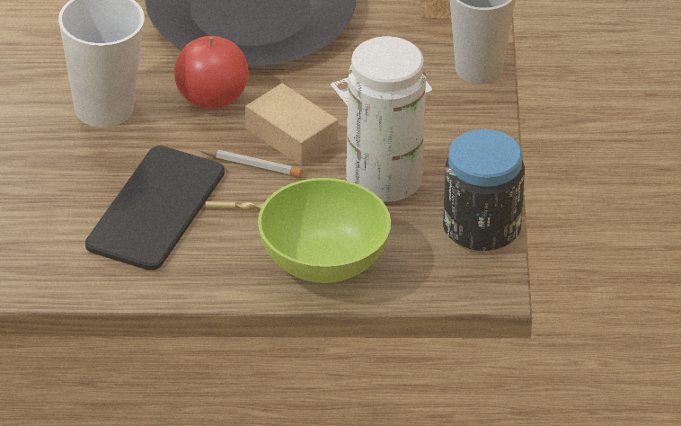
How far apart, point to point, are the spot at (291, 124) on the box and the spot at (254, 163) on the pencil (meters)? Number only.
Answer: 0.05
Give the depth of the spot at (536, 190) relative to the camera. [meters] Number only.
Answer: 4.99
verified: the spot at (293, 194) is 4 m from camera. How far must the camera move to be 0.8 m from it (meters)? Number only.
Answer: 3.2
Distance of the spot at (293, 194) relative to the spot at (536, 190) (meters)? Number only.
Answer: 1.02
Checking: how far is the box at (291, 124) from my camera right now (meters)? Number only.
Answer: 4.09
